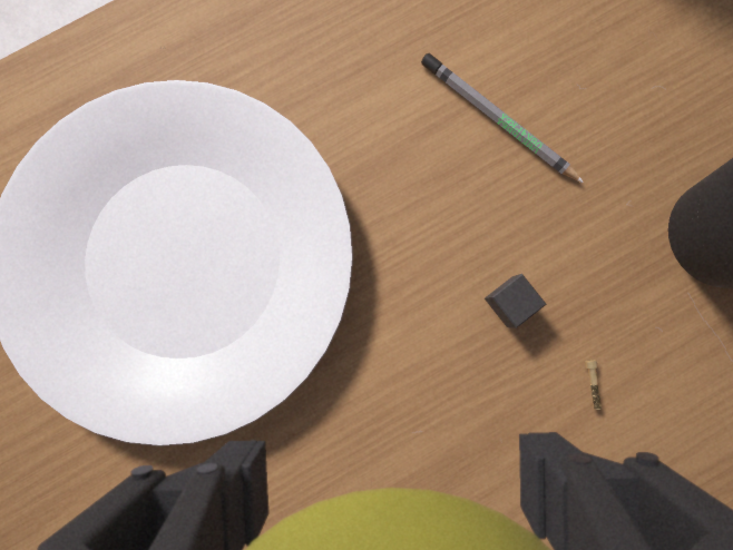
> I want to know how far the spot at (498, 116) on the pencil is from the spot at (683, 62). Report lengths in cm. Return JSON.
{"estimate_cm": 11.3}
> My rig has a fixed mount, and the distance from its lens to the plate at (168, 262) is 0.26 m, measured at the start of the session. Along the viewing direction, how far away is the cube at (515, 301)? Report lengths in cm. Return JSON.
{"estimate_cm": 23.6}
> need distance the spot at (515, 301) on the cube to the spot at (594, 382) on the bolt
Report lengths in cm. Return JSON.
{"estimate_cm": 6.4}
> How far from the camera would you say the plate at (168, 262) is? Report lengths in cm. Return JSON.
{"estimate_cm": 26}
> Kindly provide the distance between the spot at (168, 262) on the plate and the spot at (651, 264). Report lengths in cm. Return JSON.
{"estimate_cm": 26.5}
